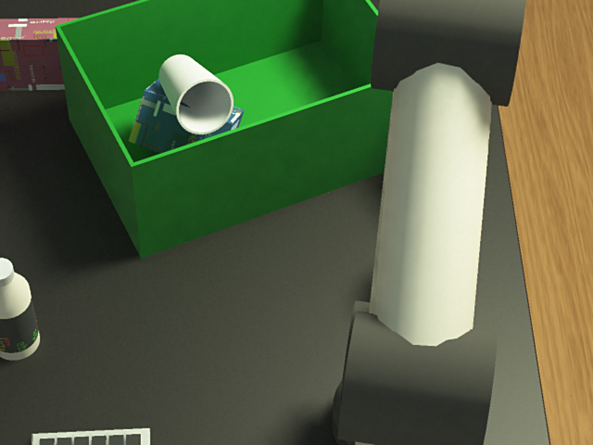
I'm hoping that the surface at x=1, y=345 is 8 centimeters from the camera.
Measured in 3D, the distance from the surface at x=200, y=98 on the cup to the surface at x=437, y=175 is 67 centimeters.
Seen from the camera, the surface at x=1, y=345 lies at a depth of 160 centimeters.
